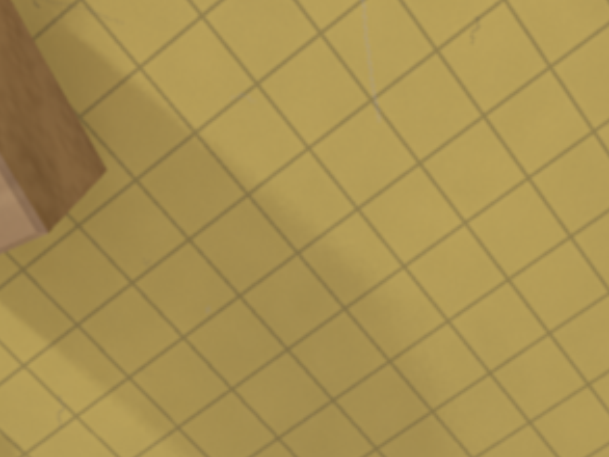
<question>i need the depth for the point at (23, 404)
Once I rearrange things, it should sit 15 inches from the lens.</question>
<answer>Maybe 8.9 inches.</answer>
